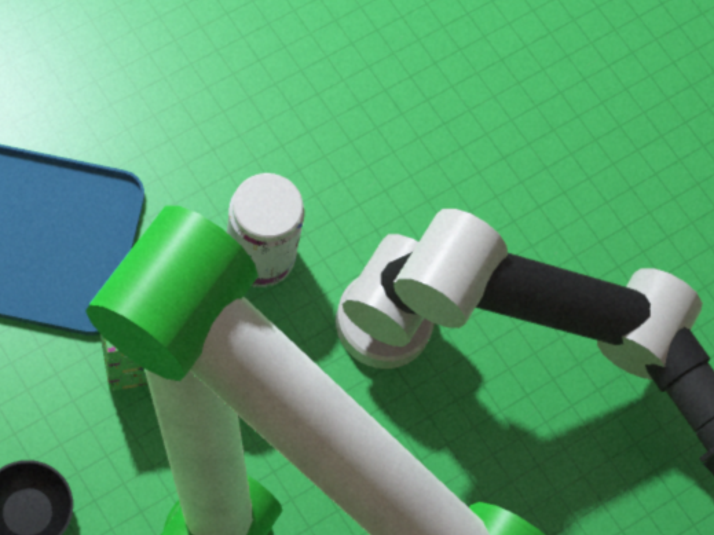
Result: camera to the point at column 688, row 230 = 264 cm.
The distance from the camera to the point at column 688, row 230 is 264 cm.
